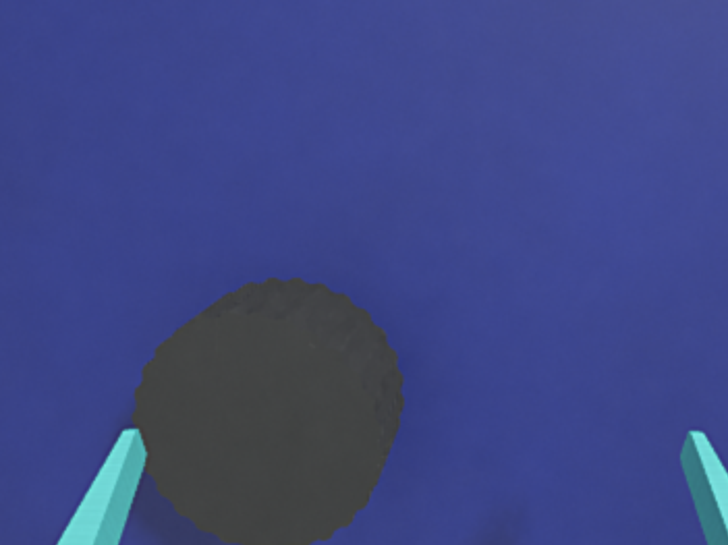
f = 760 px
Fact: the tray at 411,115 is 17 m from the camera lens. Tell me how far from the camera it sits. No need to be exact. I think there's been a mix-up: it looks like 17 cm, not 17 m.
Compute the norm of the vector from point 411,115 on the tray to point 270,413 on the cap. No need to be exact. 7 cm
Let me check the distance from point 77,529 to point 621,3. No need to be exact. 14 cm
